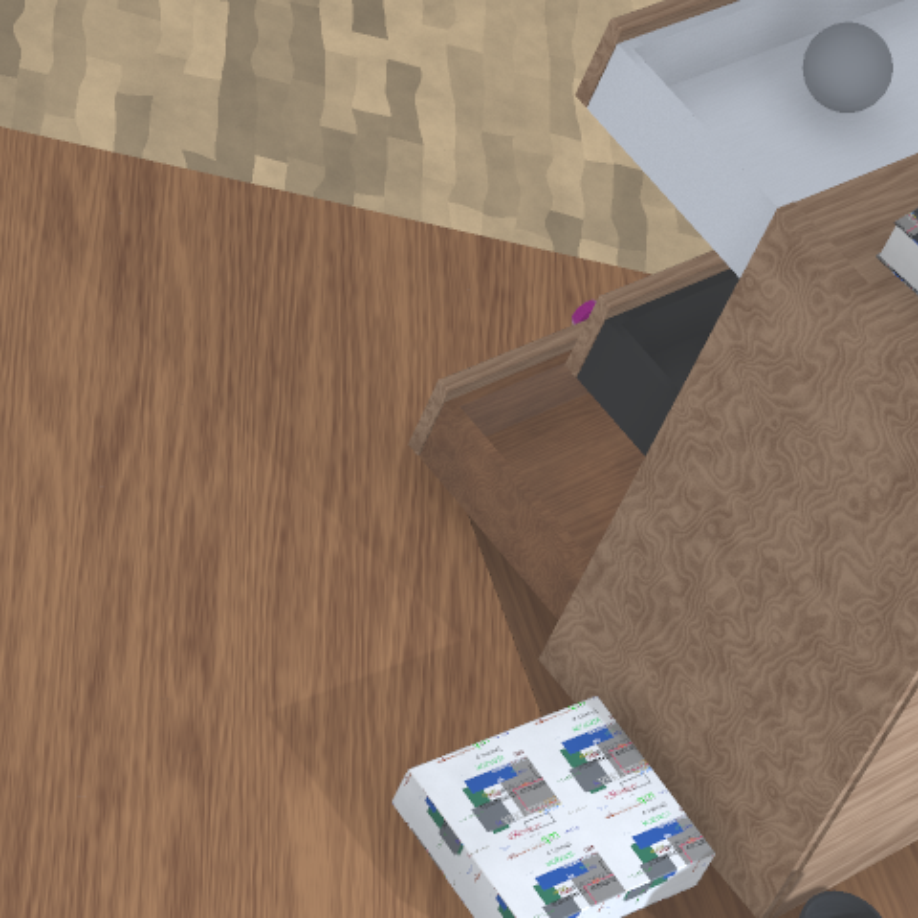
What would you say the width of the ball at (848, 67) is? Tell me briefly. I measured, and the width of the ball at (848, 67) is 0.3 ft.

0.3 ft, going by the figure you gave.

